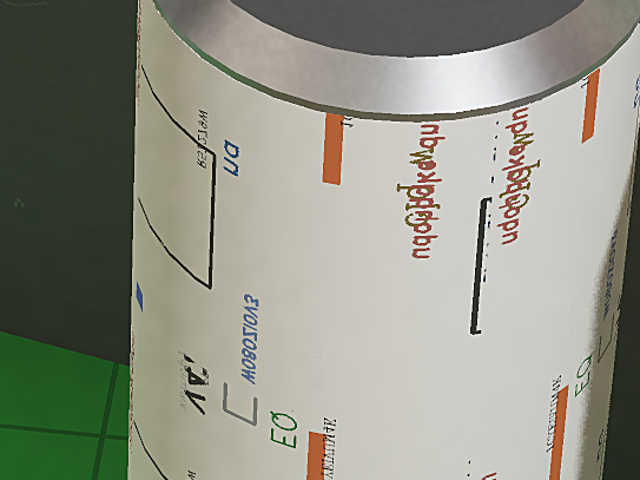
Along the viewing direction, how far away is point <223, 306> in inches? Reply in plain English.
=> The range from the camera to point <223, 306> is 21.7 inches.
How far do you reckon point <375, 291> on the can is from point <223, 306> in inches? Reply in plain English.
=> A straight line from point <375, 291> on the can to point <223, 306> would be 0.7 inches long.
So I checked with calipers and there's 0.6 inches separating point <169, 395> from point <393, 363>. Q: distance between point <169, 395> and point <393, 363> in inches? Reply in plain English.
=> In the real scene, point <169, 395> and point <393, 363> are separated by 0.6 inches, point to point.
